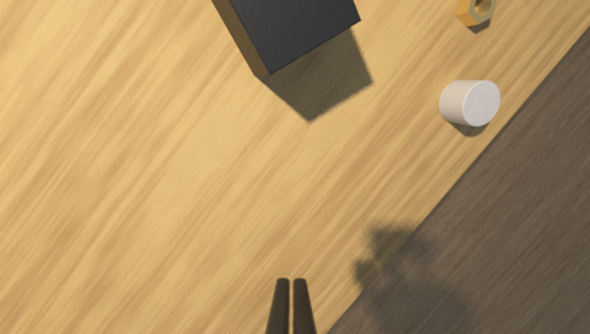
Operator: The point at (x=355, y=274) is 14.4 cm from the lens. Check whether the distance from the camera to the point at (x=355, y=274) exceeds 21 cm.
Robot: no
